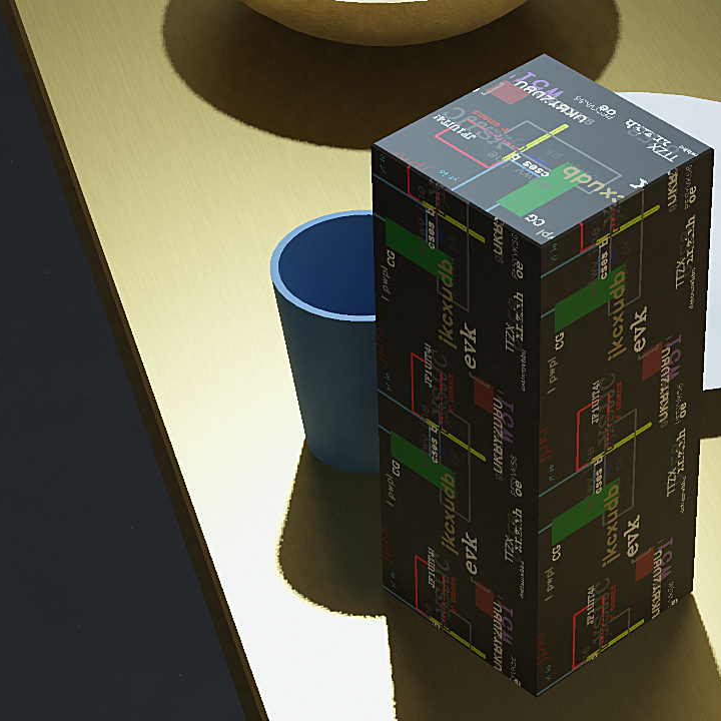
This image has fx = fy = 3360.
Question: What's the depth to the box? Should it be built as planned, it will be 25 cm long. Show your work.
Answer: Actual size ≈ 21.4 cm
Edge pixels: (516, 683), (547, 55)
Size in the image = sqrt((547 - 516)^2 + (683 - 55)^2) = 629 px
Distance = focal length * actual size / size in the image = 3360 * 21.4 / 629 = 114.3 cm
